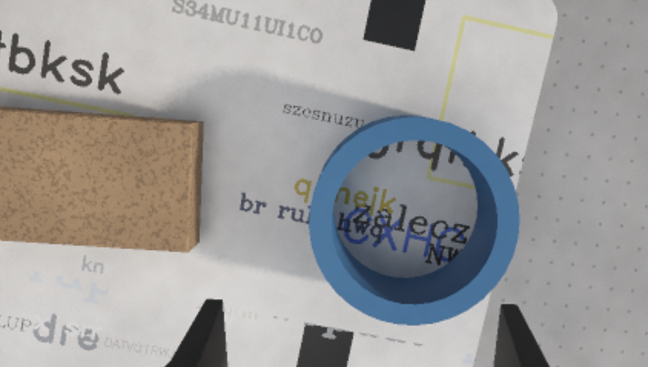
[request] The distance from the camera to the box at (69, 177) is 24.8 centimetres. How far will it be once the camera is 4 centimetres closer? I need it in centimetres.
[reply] 20.8
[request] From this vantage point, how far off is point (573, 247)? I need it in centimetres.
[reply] 26.7
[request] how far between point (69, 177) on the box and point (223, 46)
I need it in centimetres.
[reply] 7.3
